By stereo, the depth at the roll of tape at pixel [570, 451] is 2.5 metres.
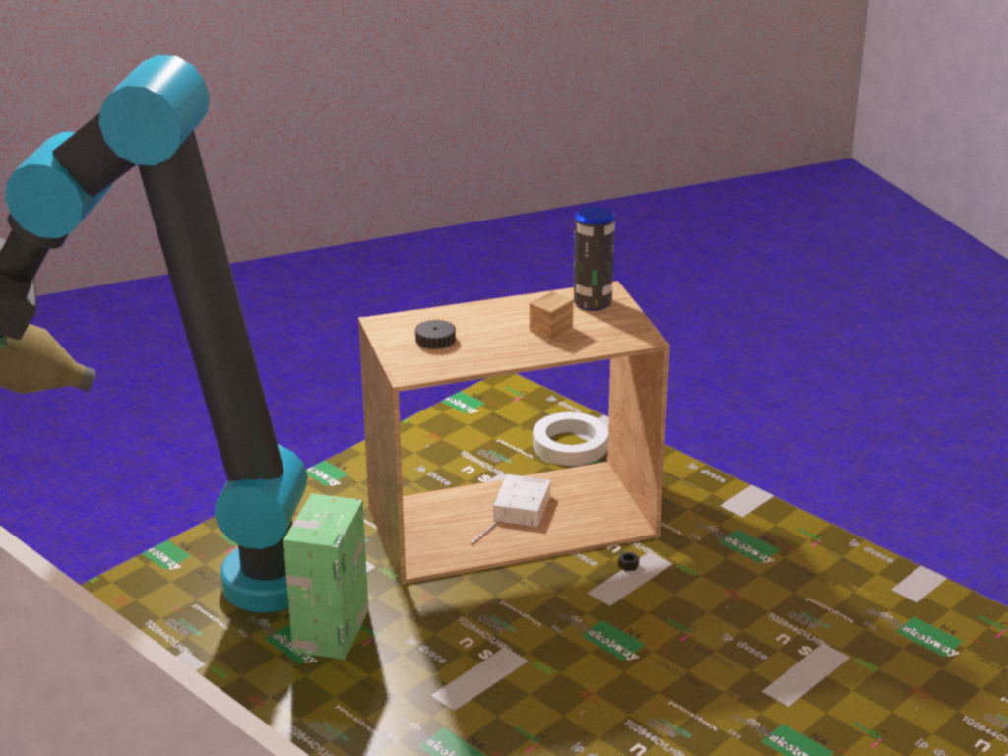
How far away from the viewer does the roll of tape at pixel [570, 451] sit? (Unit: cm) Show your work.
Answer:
Depth = 250.0 cm (given)
So the depth is 250.0 cm.
